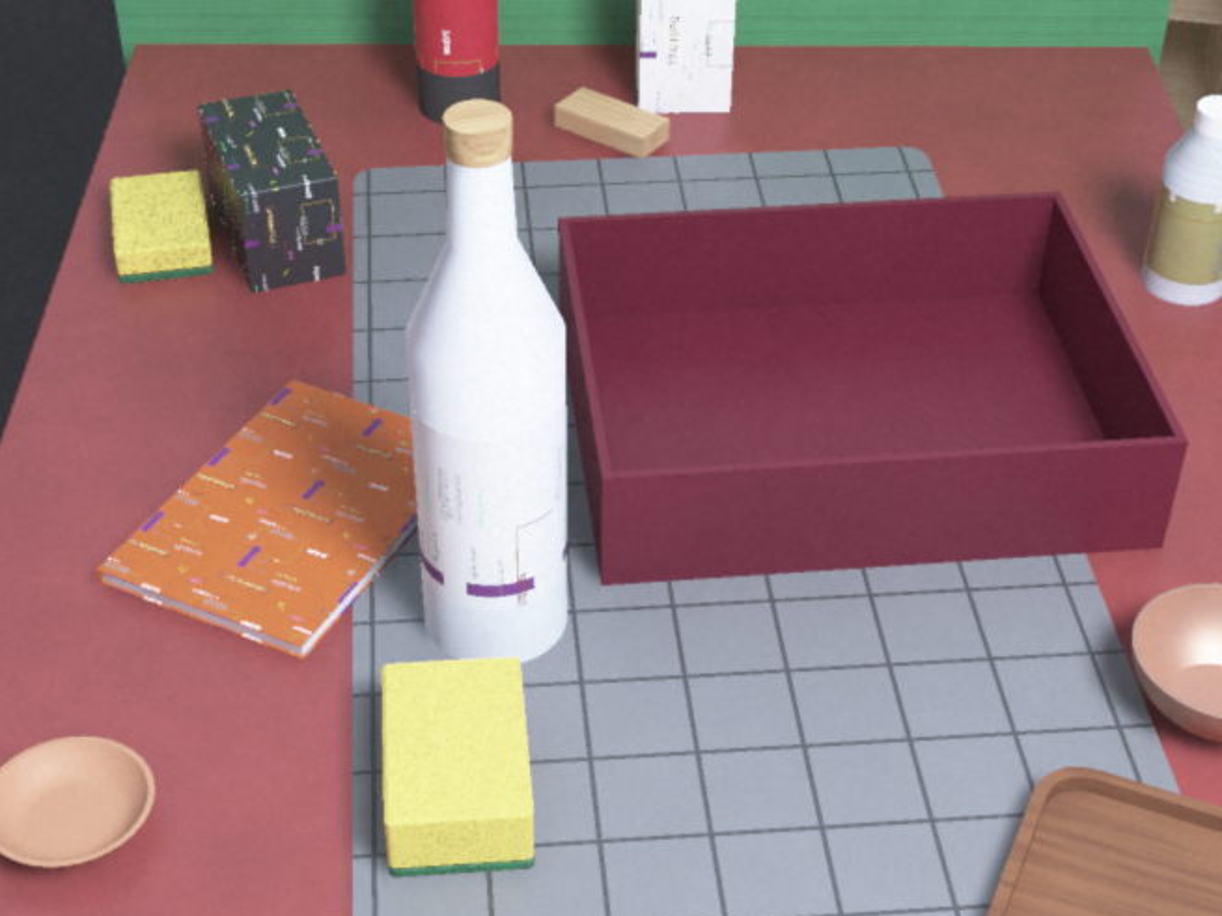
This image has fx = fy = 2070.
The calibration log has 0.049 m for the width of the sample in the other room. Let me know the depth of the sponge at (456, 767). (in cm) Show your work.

Actual size: about 6.7 cm
Endpoints: (383, 771), (527, 762)
Size in the image = sqrt((527 - 383)^2 + (771 - 762)^2) = 144 px
Depth = focal length * actual size / size in the image = 2070 * 6.7 / 144 = 96.3 cm
